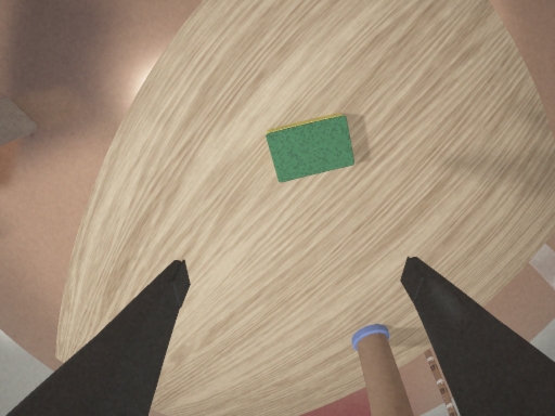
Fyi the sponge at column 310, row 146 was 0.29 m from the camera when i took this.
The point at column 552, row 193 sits 0.351 m from the camera.
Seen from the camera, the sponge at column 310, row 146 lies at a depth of 0.29 m.
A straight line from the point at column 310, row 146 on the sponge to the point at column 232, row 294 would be 0.281 m long.
